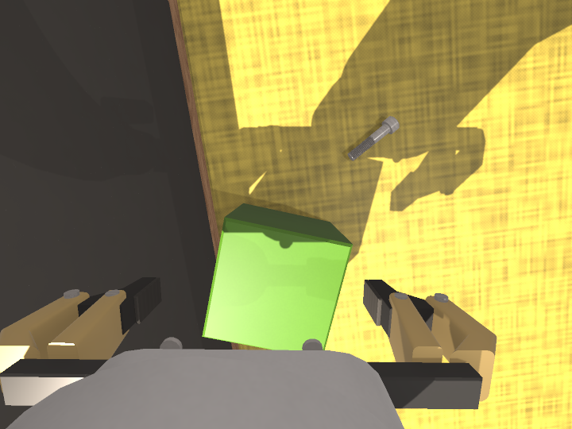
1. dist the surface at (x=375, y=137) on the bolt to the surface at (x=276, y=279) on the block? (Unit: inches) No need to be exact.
~4 inches
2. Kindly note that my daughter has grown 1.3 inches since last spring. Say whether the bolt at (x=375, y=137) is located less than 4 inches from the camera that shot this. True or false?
False
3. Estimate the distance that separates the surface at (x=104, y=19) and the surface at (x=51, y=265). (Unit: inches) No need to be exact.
~17 inches
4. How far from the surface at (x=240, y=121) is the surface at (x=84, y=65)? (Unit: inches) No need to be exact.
About 16 inches.
